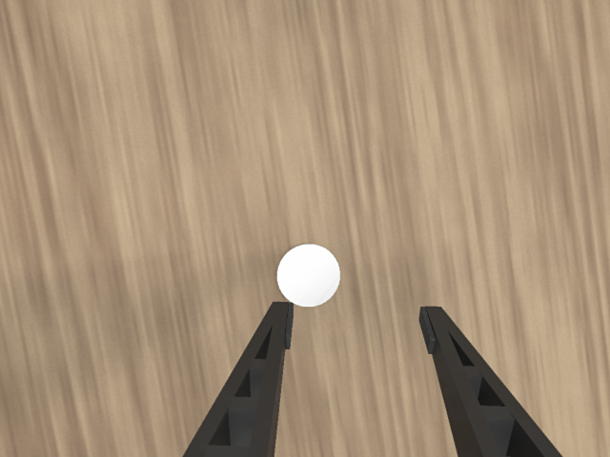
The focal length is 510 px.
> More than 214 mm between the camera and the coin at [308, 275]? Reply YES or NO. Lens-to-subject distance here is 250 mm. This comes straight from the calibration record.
YES
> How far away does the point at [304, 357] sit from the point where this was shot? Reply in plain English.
The camera is 255 mm from the point at [304, 357].
